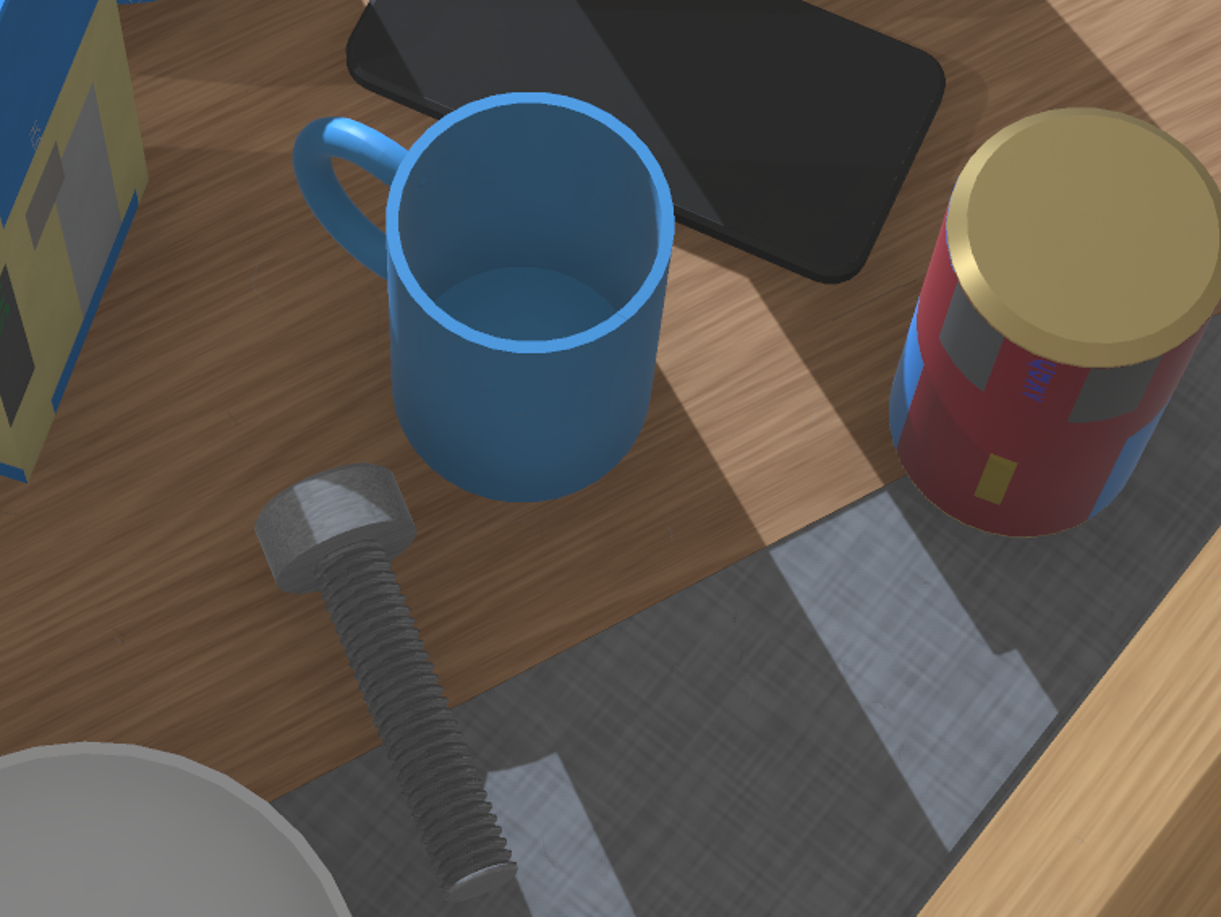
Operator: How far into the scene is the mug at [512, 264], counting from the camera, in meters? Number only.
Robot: 0.915
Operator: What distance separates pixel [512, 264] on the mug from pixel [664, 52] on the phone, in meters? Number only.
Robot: 0.075
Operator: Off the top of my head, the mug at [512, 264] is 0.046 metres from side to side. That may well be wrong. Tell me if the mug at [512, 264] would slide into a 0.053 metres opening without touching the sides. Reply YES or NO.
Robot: NO
